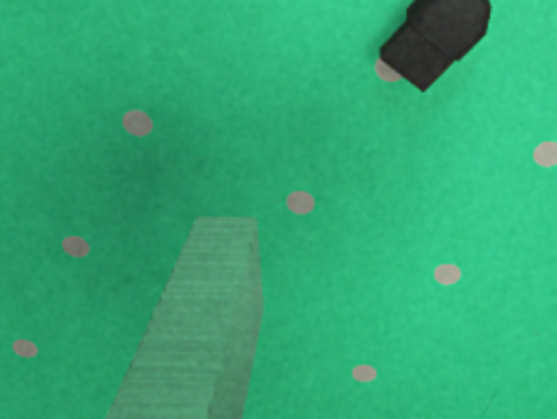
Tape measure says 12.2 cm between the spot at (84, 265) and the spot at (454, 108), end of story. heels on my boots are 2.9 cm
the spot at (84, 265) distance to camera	25 cm
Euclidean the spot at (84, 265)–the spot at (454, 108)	12.2 cm
